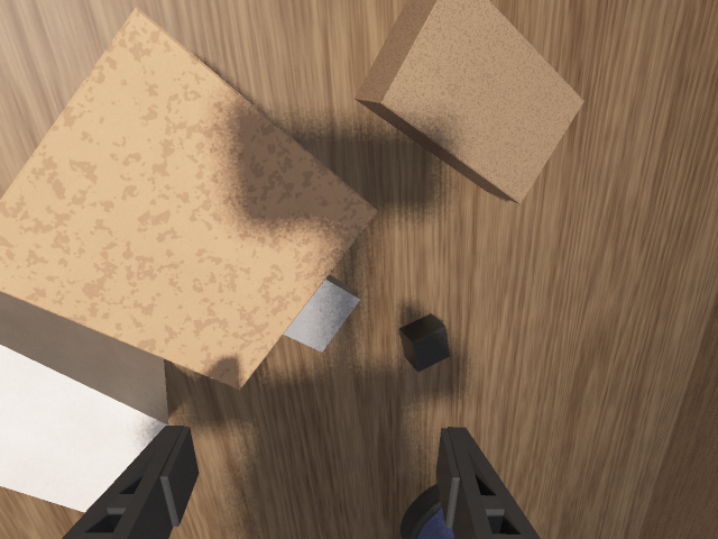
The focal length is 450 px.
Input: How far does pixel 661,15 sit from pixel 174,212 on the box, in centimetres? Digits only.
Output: 37
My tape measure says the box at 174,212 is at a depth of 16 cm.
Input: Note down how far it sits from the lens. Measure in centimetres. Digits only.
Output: 16
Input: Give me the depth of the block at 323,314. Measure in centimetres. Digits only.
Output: 29
